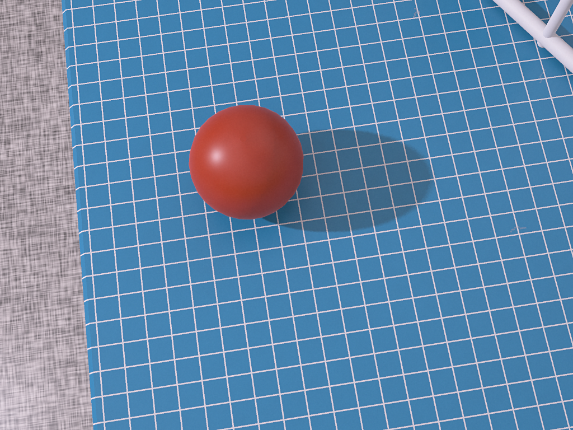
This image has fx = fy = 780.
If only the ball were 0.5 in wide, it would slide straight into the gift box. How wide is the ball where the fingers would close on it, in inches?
approximately 1.6 in

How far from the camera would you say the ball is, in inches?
approximately 10.7 in

